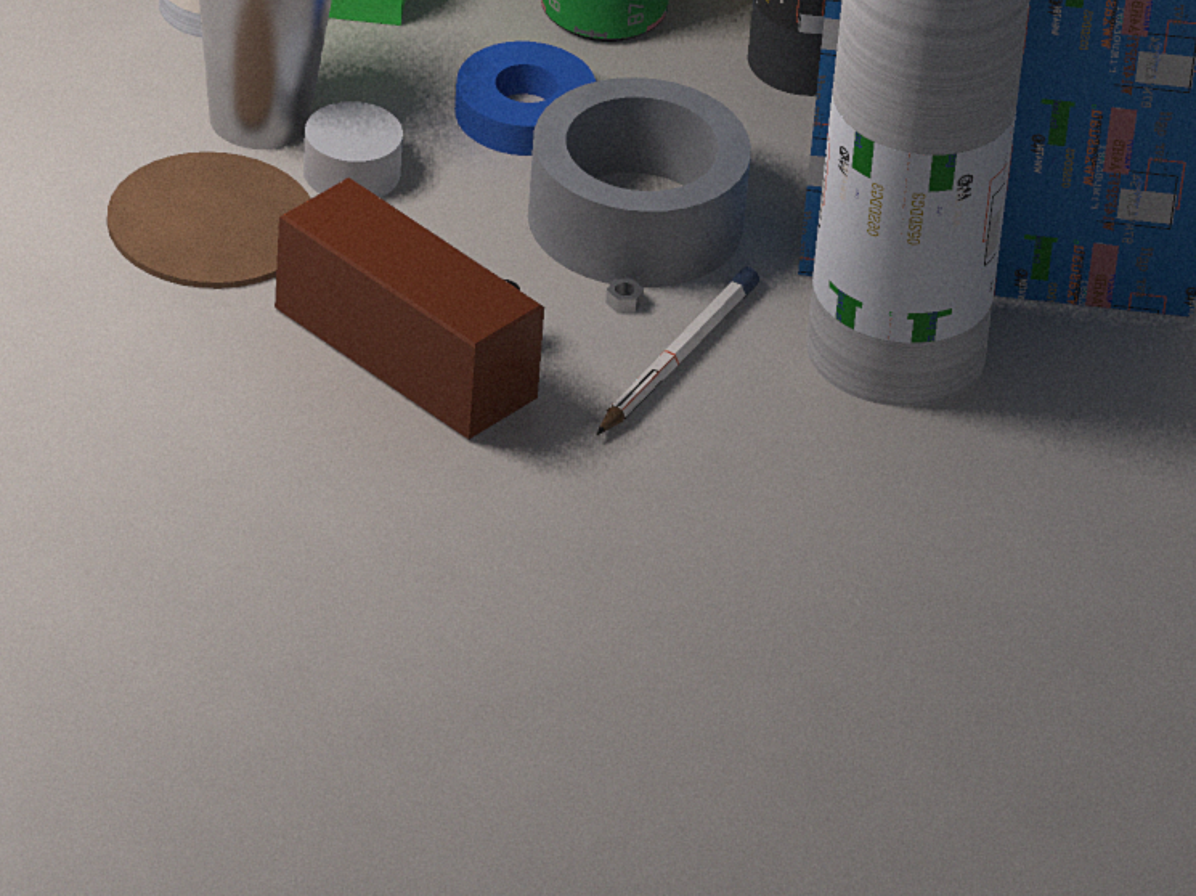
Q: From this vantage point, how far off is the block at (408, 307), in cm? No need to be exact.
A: approx. 373 cm
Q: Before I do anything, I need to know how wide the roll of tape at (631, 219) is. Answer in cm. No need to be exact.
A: approx. 11 cm
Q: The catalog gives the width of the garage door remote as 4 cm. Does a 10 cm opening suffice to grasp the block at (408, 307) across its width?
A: yes
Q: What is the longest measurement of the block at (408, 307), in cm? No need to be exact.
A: approx. 15 cm
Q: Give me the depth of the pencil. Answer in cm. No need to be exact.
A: approx. 378 cm
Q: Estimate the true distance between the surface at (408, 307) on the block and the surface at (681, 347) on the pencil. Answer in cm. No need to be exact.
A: approx. 15 cm
